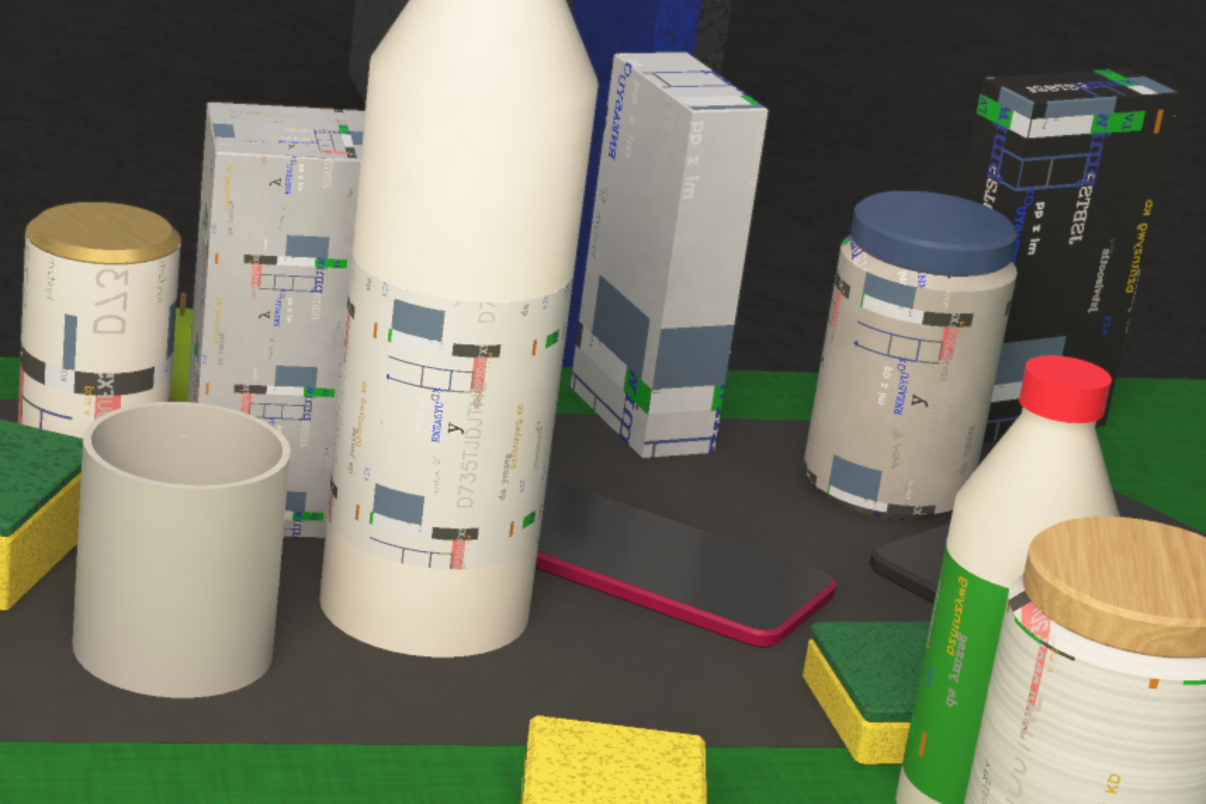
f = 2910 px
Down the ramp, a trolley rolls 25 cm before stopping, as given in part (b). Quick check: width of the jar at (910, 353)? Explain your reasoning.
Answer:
Depth ≈ 131.8 cm
Endpoints: (825, 340), (996, 370)
Span in pixels = √((996 − 825)² + (370 − 340)²) = 174 px
Physical span = depth × span in pixels ÷ focal length = 131.8 × 174 ÷ 2910 = 7.9 cm
